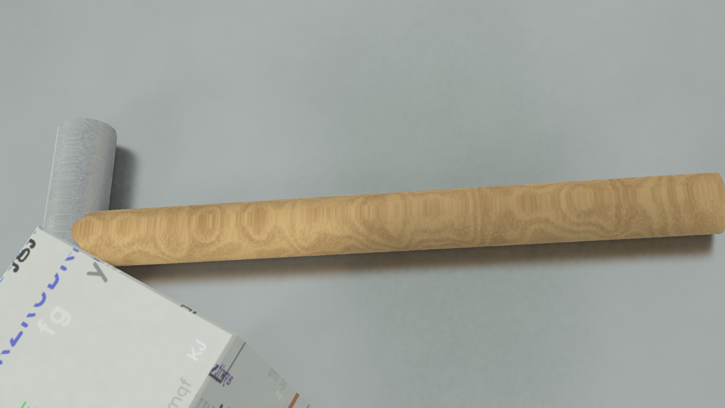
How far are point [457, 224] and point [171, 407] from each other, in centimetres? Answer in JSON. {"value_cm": 17.6}
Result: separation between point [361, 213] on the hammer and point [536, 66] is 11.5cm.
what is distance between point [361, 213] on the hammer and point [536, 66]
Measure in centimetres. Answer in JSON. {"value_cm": 11.5}
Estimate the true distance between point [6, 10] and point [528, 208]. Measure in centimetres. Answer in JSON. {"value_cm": 30}
